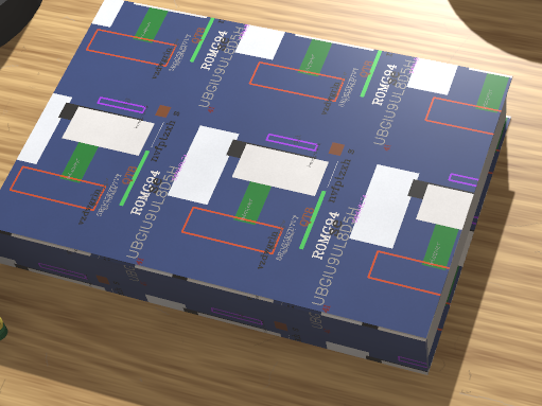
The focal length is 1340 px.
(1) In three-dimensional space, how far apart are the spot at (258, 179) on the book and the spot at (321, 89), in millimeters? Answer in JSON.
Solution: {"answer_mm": 55}
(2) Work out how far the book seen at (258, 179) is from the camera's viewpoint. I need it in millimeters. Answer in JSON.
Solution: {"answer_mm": 581}
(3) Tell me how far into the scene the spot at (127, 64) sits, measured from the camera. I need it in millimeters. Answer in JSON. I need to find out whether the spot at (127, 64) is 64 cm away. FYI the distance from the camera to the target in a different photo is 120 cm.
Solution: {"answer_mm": 627}
